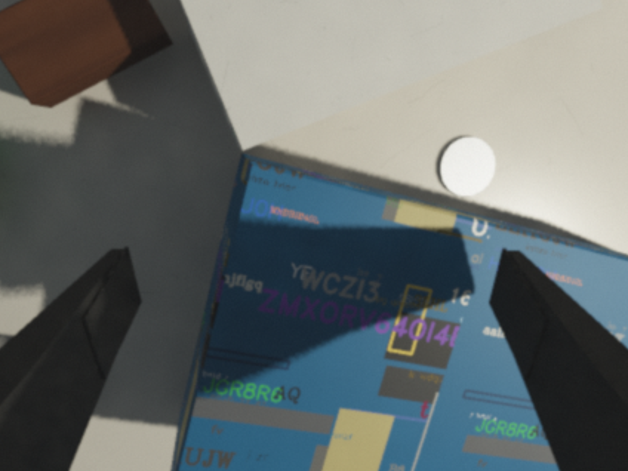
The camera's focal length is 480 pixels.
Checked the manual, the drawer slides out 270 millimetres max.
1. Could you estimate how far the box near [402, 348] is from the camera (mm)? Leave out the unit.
132
